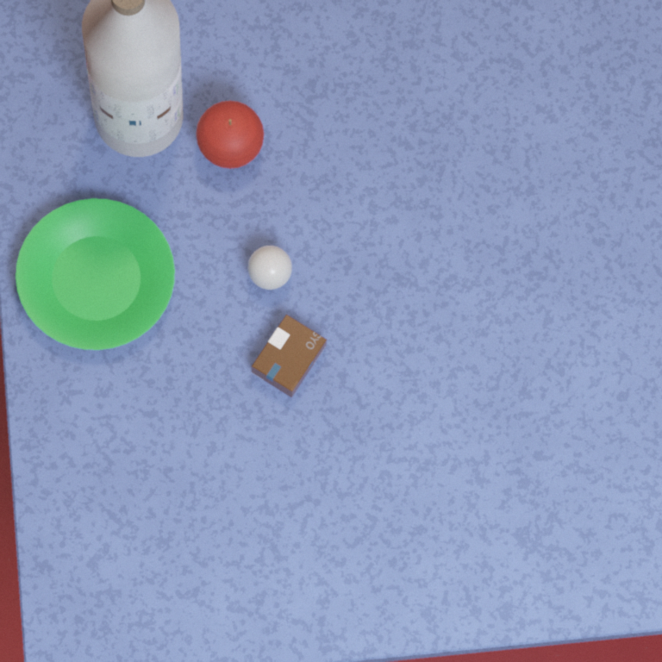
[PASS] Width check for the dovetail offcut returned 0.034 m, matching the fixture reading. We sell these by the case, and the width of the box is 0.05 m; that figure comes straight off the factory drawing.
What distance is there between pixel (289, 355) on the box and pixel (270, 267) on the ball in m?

Roughly 0.09 m

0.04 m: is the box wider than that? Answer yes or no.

Yes

